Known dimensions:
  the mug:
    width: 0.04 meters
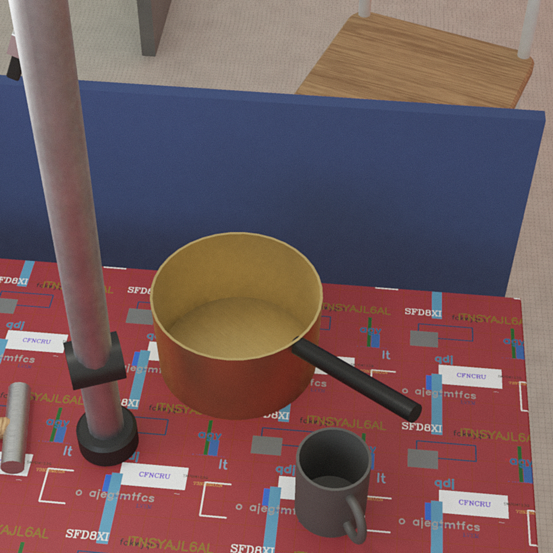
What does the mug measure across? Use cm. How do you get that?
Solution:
Physical size = 4.0 cm (given)
No estimate is needed, so the answer is 4.0 cm.
